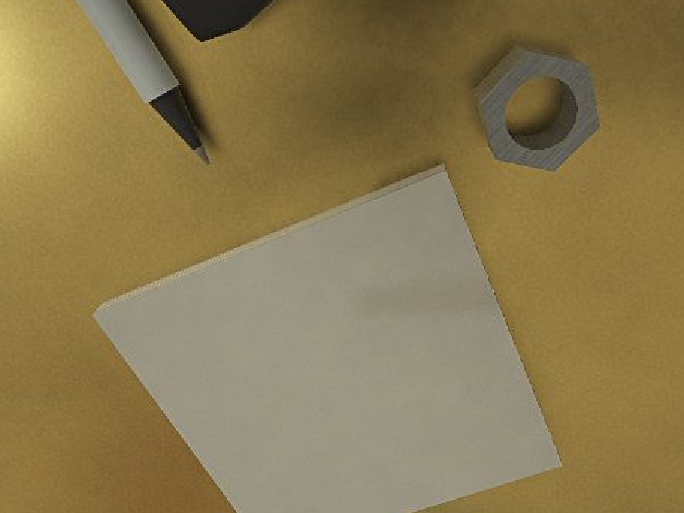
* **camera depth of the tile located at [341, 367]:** 14.2 cm.
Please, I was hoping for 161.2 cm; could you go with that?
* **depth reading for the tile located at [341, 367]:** 14.2 cm.
